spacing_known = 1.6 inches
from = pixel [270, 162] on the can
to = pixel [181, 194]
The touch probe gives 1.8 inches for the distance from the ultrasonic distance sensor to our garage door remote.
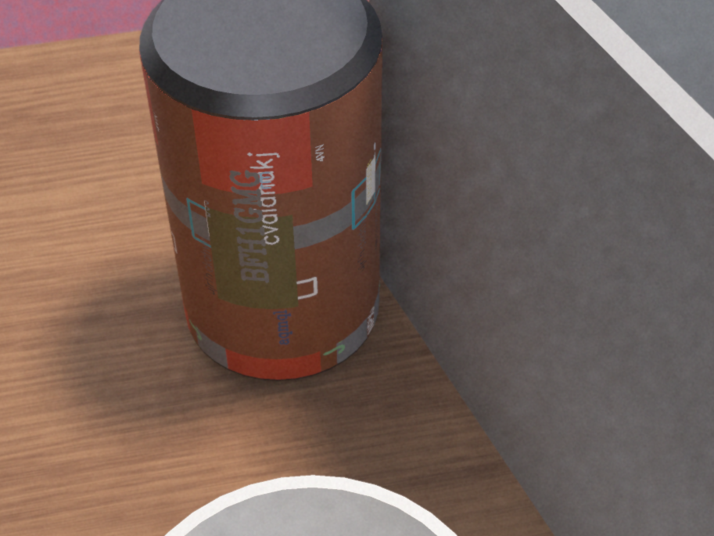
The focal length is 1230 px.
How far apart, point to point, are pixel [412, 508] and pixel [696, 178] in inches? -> A string stretched from pixel [412, 508] to pixel [696, 178] would measure 4.1 inches.
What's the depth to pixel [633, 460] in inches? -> Pixel [633, 460] has a depth from the camera of 13.4 inches.
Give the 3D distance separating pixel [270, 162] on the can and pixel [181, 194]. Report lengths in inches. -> The vector from pixel [270, 162] on the can to pixel [181, 194] has a length of 1.6 inches.
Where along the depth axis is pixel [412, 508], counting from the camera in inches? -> The depth at pixel [412, 508] is 11.8 inches.
